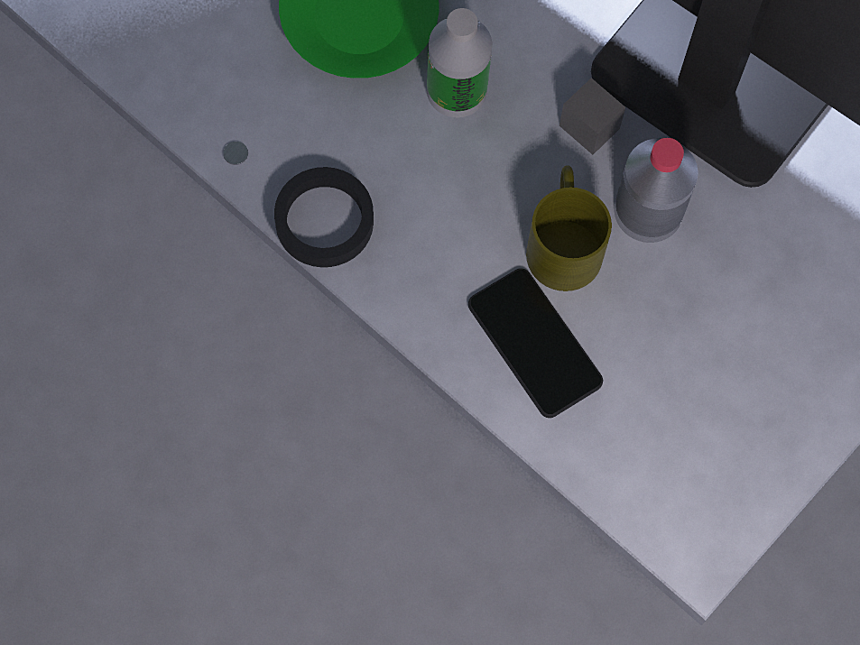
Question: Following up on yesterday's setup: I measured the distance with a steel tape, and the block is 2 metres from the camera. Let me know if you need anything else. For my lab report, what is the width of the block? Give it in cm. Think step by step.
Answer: Distance = 200.0 cm (given)
Endpoints: (570, 97), (613, 134)
Span in pixels = sqrt((613 - 570)^2 + (134 - 97)^2) = 57 px
Focal length: about 1960 px
Actual span = distance * span in pixels / focal length = 200.0 * 57 / 1960 = 5.8 cm
